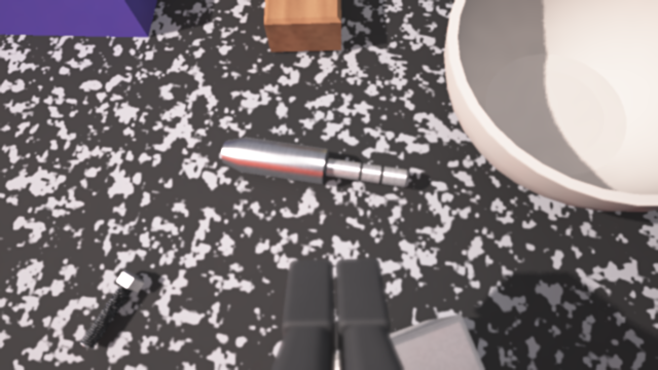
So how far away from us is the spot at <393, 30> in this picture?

about 0.181 metres

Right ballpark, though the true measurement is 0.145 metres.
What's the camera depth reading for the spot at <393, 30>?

0.145 metres

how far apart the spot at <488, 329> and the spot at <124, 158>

about 0.118 metres

